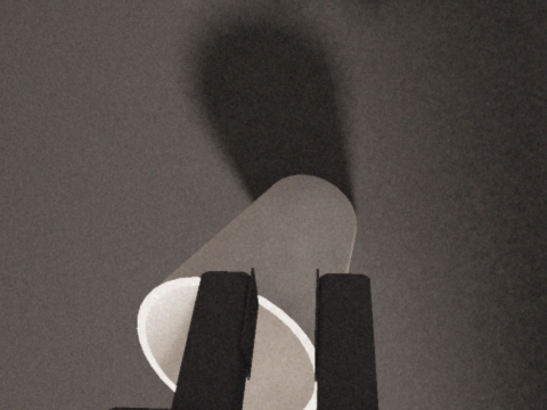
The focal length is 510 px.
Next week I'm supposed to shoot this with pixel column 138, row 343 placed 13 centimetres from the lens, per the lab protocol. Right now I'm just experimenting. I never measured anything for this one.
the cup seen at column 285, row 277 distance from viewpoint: 16 centimetres.
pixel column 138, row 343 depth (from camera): 34 centimetres.
